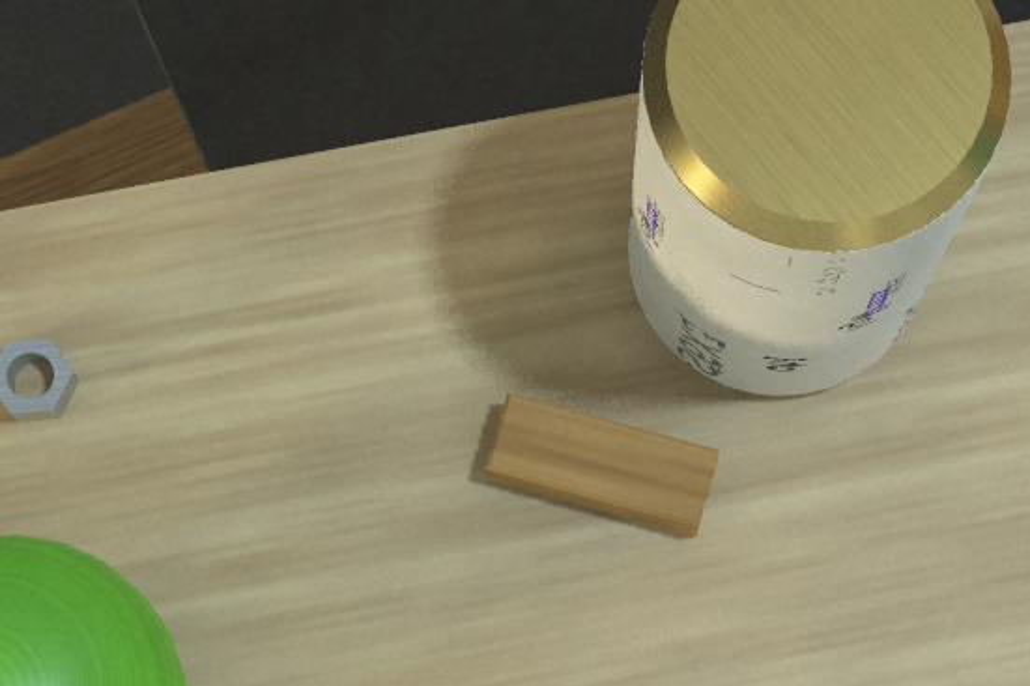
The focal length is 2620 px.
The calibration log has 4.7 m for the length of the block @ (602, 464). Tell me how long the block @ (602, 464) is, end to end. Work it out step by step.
4.7 m can't be right, so I'll go by the picture.
Distance ≈ 56.0 cm
Opposite edges: (496, 434), (707, 493)
Size in the image = √((707 - 496)² + (493 - 434)²) = 219 px
True size = distance · size in the image / focal length = 56.0 · 219 / 2620 = 4.7 cm
